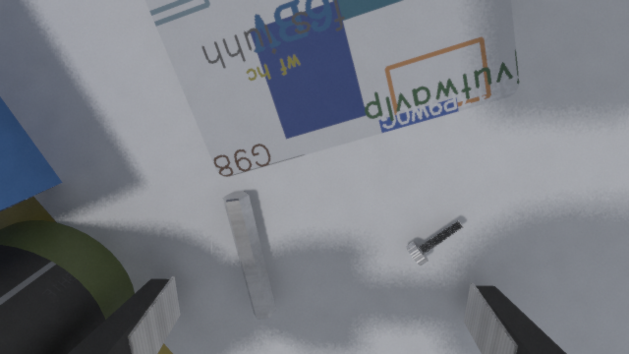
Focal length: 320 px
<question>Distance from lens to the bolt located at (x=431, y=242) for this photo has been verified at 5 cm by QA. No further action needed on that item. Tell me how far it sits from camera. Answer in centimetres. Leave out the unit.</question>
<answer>5</answer>
